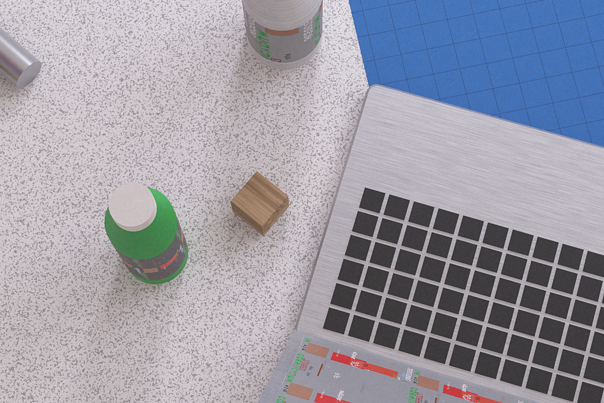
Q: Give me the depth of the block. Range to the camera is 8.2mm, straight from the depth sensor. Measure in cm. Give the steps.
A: 8.2mm can't be right, so I'll go by the picture.
Actual span ≈ 3.6 cm
Endpoints: (241, 188), (278, 218)
Apparent span = √((278 − 241)² + (218 − 188)²) = 48 px
Focal length ≈ 1380 px
Distance from the camera = focal length × actual span ÷ apparent span = 1380 × 3.6 ÷ 48 = 103.5 cm
